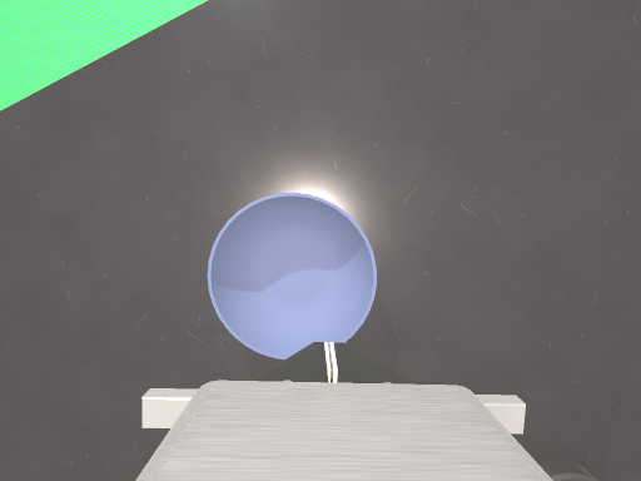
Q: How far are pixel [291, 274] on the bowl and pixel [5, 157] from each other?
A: It comes to 319 millimeters.
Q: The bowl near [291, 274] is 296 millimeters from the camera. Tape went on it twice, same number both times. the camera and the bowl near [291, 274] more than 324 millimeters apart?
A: no
